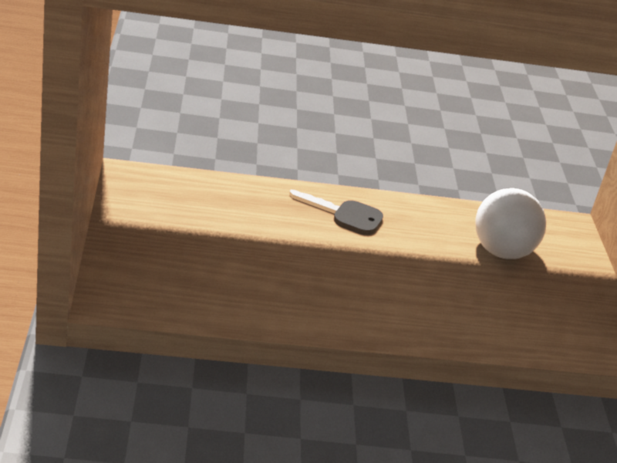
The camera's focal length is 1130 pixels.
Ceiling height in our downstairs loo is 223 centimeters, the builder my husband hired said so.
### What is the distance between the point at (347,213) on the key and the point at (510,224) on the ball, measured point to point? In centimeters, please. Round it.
approximately 10 centimeters

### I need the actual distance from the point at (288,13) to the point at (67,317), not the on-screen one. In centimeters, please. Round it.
approximately 19 centimeters

